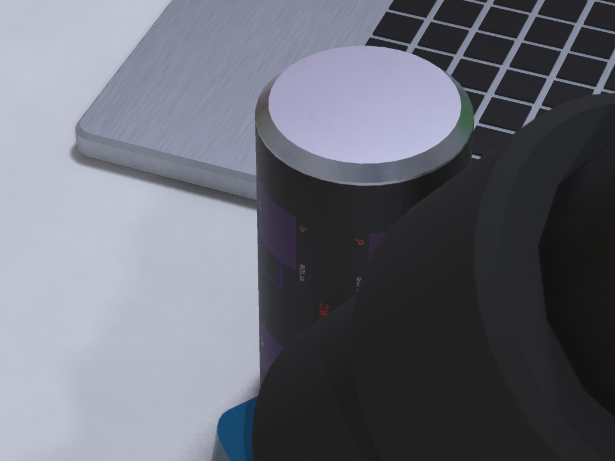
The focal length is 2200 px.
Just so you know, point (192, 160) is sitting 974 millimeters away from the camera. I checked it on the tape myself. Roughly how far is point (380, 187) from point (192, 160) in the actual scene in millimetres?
223 millimeters

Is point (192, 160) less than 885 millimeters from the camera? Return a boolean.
false

